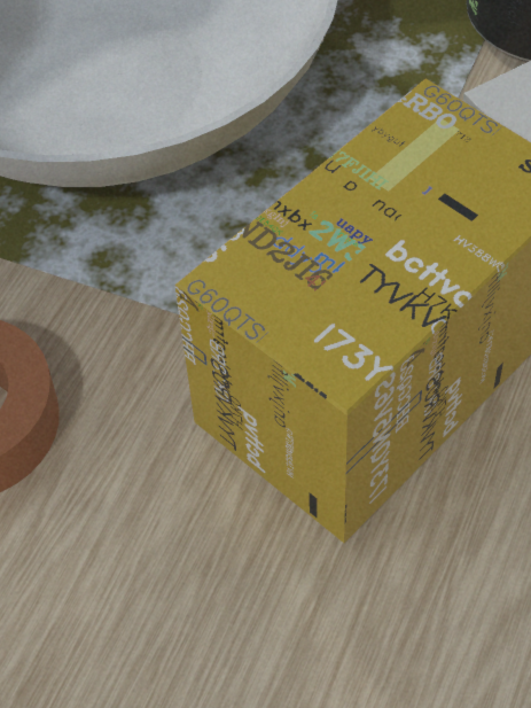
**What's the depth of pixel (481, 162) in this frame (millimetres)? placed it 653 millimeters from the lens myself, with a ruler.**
653 millimeters

